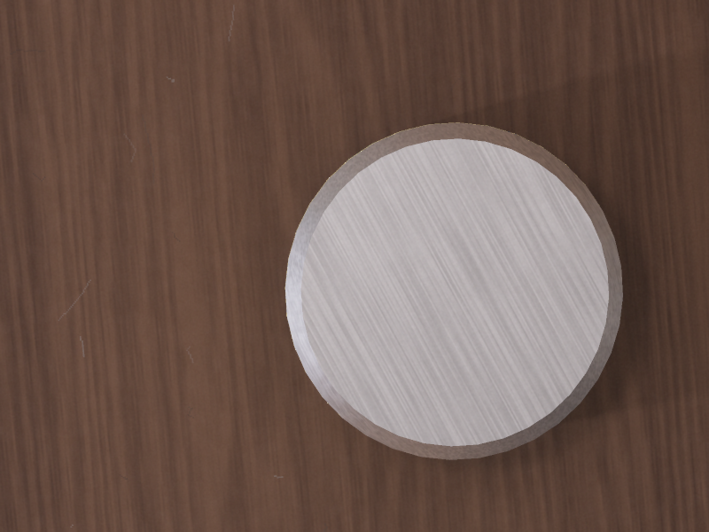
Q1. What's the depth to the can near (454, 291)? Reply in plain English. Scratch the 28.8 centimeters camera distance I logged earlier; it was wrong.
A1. About 54.4 centimeters from the camera.

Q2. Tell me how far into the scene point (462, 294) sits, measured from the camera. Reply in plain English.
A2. Maybe 54.4 centimeters.

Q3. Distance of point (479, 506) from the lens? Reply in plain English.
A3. Point (479, 506) sits about 58.2 centimeters away.

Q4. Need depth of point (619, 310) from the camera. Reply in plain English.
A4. Point (619, 310) sits about 54.8 centimeters away.

